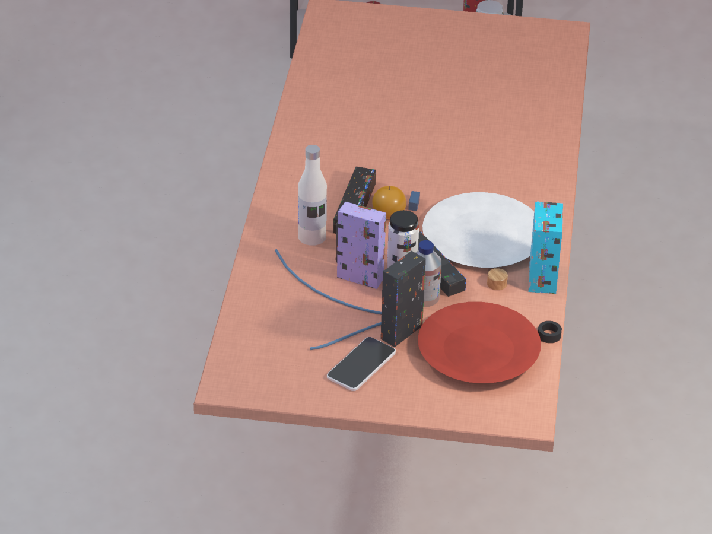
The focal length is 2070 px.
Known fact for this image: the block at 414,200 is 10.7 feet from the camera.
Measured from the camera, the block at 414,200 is 10.7 feet away.
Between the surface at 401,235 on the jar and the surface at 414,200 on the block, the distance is 0.6 feet.
